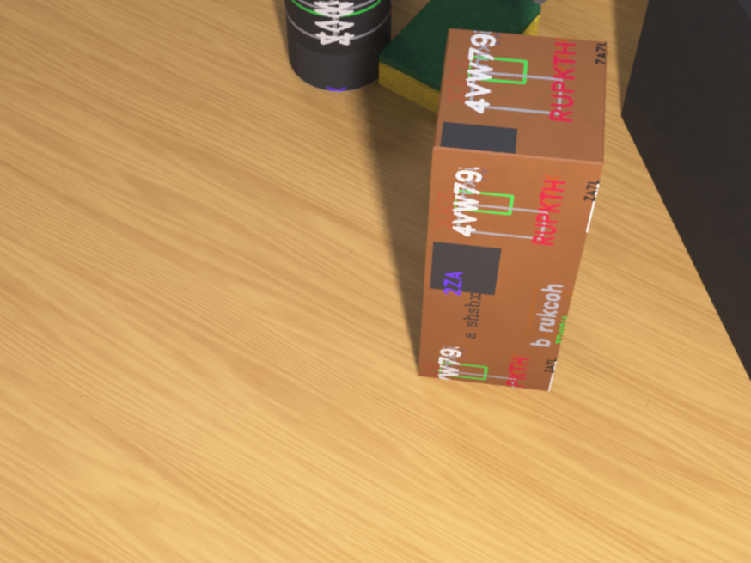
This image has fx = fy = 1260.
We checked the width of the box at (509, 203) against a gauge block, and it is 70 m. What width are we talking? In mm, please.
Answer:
Roughly 70 millimeters. The 70 m figure must have the wrong number or unit.
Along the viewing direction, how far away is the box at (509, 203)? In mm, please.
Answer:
546 millimeters
